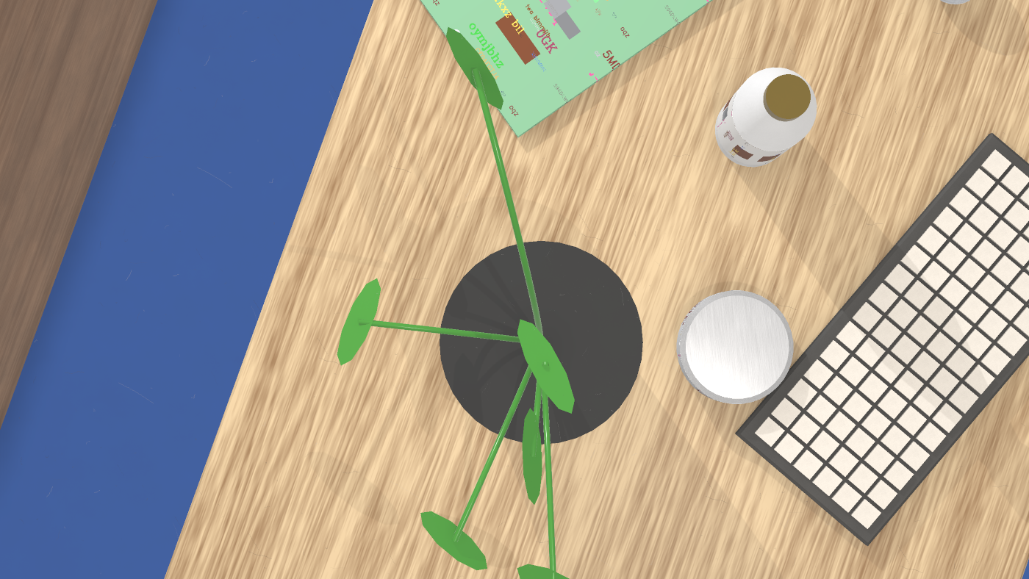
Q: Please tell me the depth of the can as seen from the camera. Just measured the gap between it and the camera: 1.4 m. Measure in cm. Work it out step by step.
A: Depth: about 140.0 cm (your figure)
No estimate is needed, so the answer is 140.0 cm.
